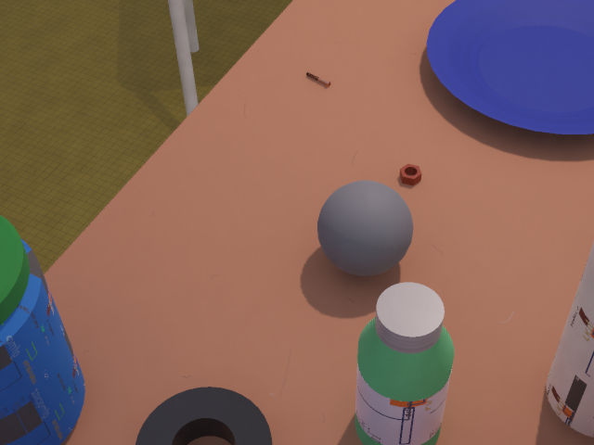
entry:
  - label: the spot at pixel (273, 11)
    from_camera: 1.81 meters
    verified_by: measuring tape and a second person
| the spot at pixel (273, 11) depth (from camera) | 1.81 meters |
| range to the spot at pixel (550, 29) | 0.53 meters |
